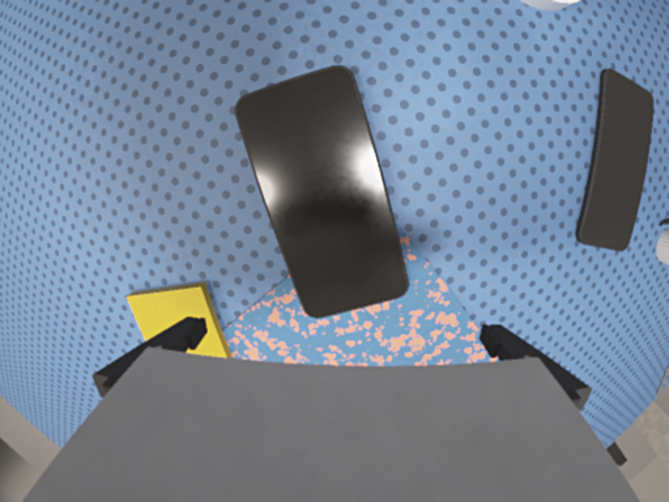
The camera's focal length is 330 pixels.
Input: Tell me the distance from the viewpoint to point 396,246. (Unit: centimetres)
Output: 20.3
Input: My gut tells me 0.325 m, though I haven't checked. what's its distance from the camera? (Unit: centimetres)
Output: 20.3
